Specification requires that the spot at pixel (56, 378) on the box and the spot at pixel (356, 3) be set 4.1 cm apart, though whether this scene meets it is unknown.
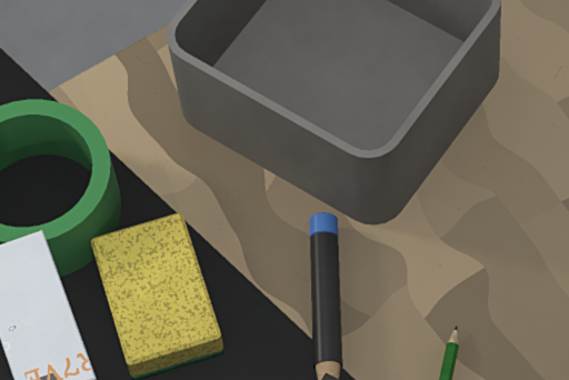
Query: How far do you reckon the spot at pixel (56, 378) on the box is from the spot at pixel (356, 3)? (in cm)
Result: 40.3
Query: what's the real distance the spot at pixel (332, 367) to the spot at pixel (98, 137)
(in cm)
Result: 19.7
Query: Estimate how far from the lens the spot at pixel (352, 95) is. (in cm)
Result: 142.7
